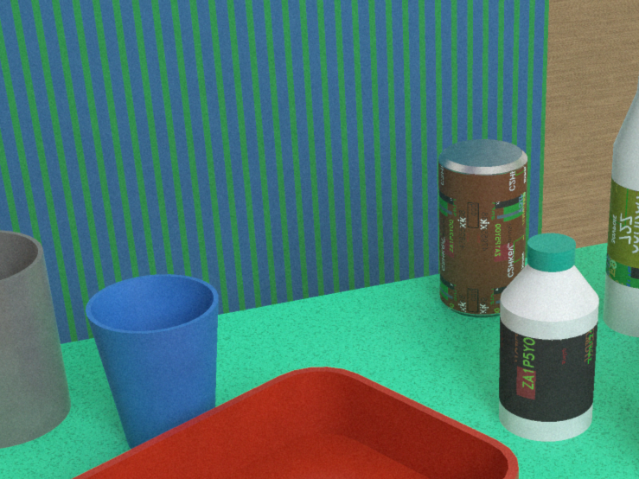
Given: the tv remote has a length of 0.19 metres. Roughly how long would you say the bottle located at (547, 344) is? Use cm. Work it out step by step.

Depth ≈ 81.9 cm
Endpoints: (543, 440), (553, 234)
Span in pixels = √((553 - 543)² + (440 - 234)²) = 206 px
Focal length ≈ 1290 px
Physical span = depth · span in pixels / focal length = 81.9 · 206 / 1290 = 13.1 cm
